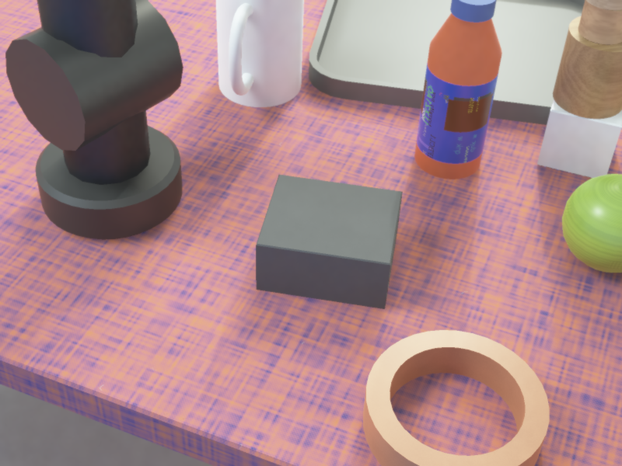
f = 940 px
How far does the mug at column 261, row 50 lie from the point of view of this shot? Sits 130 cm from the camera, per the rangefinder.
130 cm
